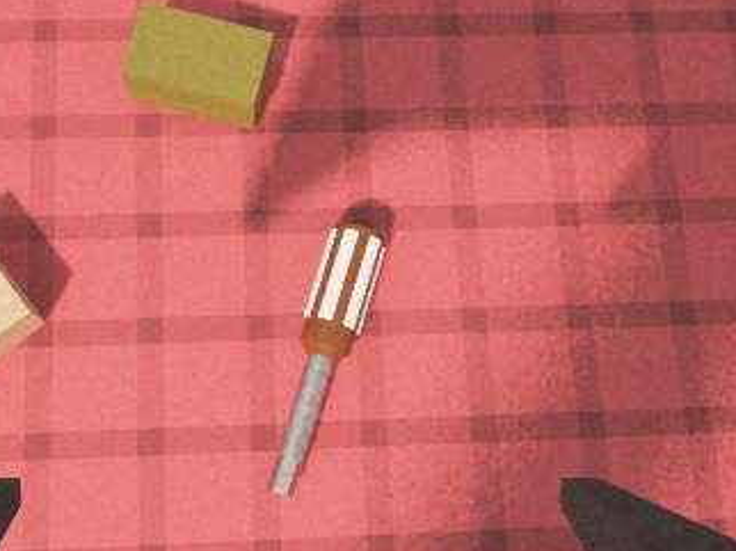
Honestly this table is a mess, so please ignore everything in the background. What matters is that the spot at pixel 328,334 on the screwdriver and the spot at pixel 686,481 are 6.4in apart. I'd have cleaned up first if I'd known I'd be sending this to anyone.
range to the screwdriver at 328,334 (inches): 13.5
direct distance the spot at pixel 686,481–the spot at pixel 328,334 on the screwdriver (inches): 6.4
